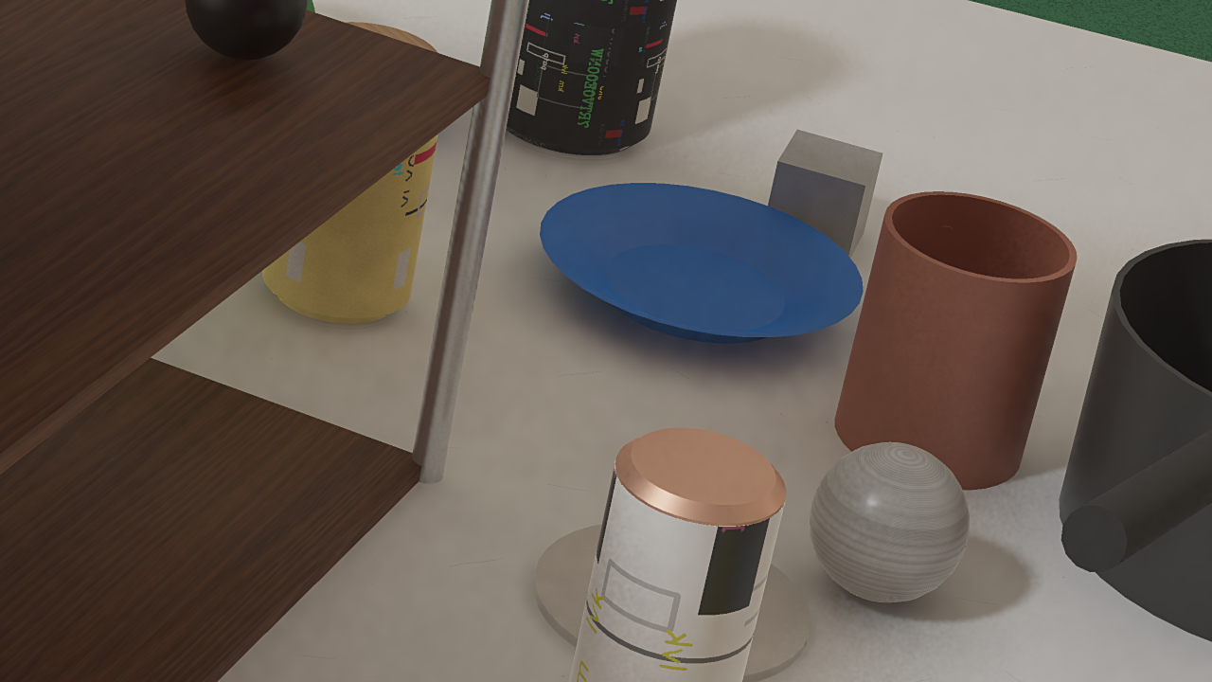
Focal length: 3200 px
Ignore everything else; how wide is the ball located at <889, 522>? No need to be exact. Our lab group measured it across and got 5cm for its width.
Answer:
5cm
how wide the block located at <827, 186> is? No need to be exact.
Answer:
4cm
